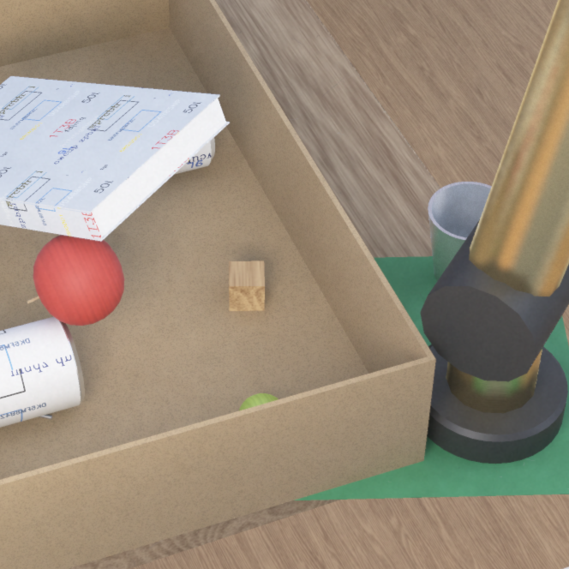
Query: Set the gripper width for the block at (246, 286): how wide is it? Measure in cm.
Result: 3 centimetres
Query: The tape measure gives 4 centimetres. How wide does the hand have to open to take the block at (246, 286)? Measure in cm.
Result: 4 centimetres
